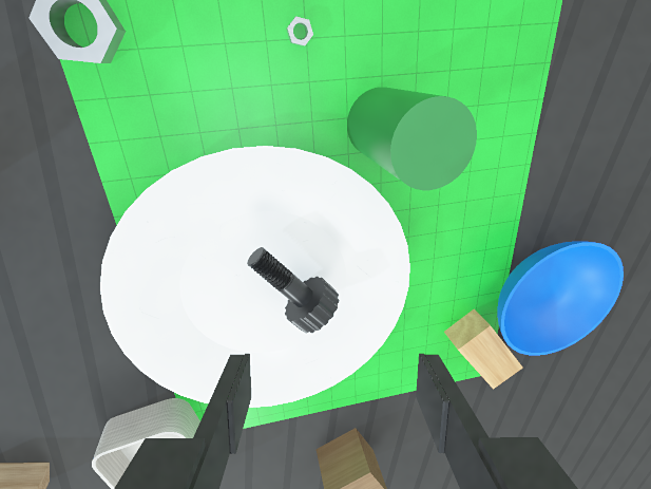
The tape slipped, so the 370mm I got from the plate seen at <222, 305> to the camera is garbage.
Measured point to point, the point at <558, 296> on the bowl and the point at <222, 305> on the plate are 301mm apart.
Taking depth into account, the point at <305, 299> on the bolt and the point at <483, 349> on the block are 176mm apart.
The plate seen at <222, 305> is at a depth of 271mm.
